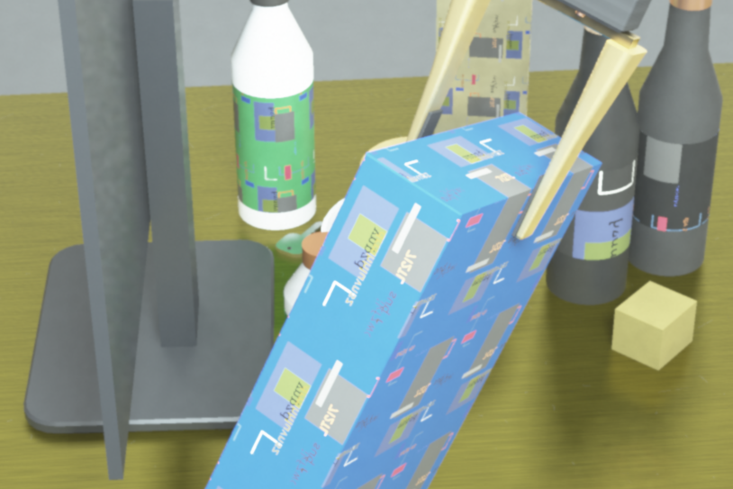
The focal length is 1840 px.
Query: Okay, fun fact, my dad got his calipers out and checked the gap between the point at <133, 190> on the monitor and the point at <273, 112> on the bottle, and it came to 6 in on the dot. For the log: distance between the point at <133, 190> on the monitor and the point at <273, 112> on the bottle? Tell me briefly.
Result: 6 in, going by the figure you gave.
